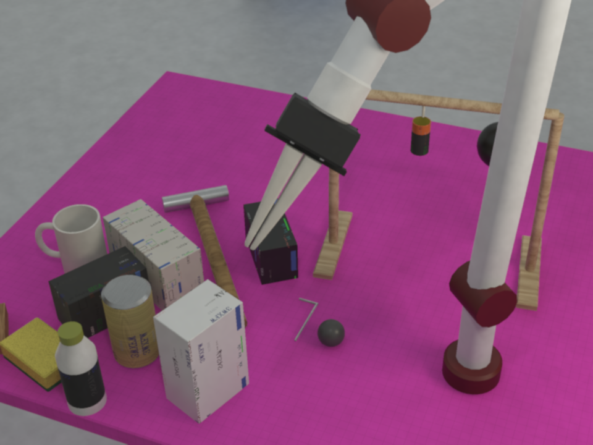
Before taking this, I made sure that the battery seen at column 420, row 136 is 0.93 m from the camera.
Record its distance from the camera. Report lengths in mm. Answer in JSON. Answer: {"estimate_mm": 930}
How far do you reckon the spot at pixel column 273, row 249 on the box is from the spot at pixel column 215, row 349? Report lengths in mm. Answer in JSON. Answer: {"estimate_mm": 183}
